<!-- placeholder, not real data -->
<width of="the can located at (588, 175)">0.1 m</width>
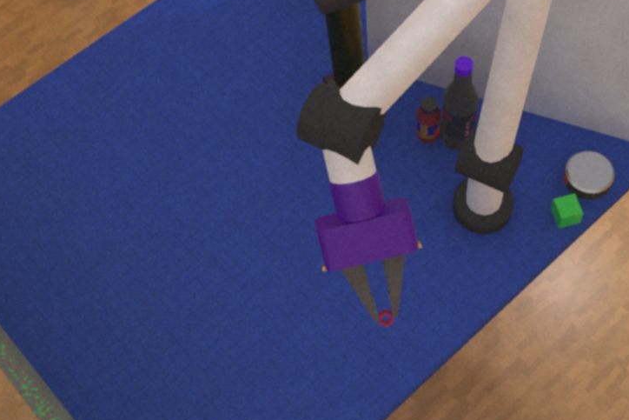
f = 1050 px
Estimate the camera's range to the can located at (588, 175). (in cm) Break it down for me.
True size ≈ 8.3 cm
Endpoints: (565, 167), (611, 183)
Apparent size = √((611 − 565)² + (183 − 167)²) = 49 px
Depth = focal length × true size ÷ apparent size = 1050 × 8.3 ÷ 49 = 177.9 cm
